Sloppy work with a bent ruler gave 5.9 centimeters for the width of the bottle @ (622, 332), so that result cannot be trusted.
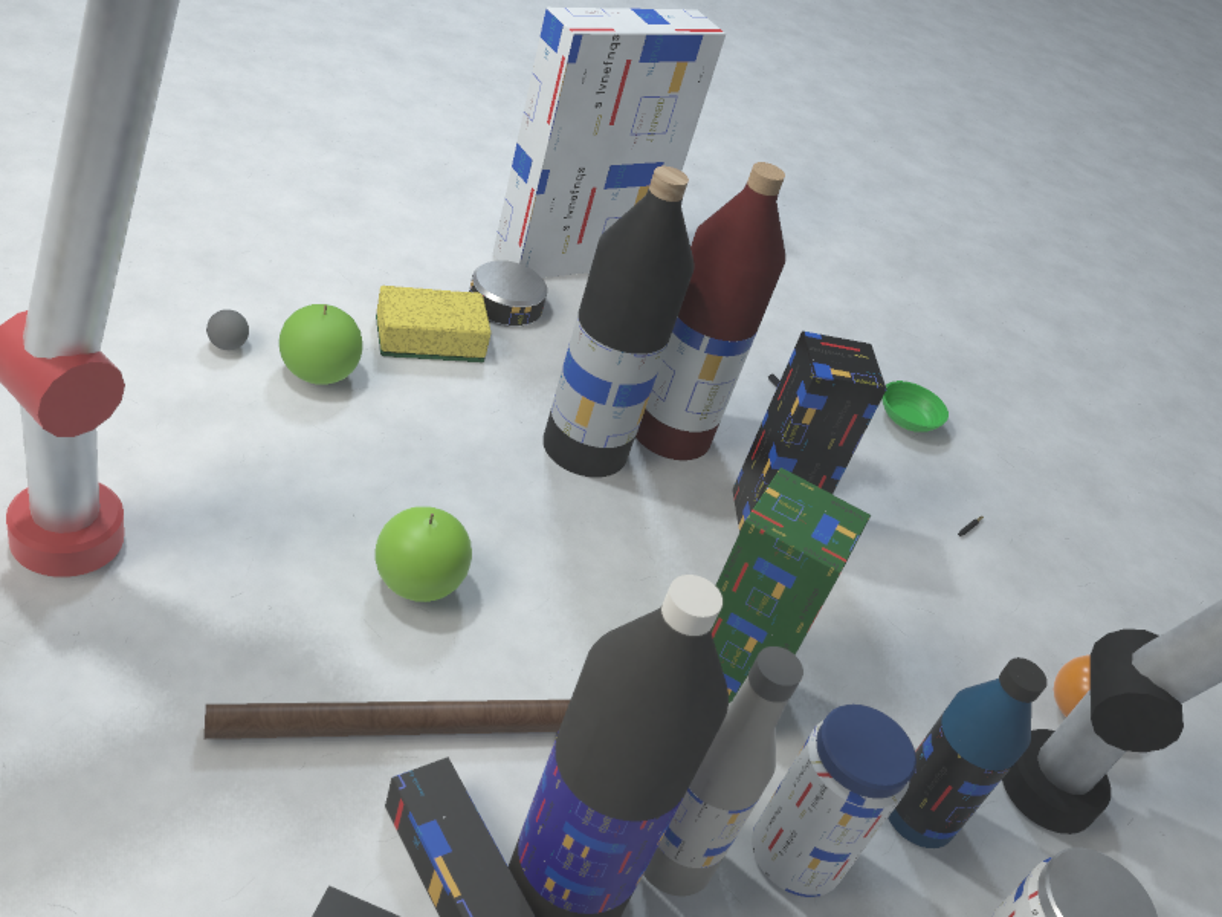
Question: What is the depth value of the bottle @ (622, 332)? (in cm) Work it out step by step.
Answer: Real size: about 8.3 cm
Endpoints: (581, 306), (670, 336)
Size in the image = sqrt((670 - 581)^2 + (336 - 306)^2) = 94 px
Focal length: about 1190 px
Distance = focal length * real size / size in the image = 1190 * 8.3 / 94 = 105.1 cm
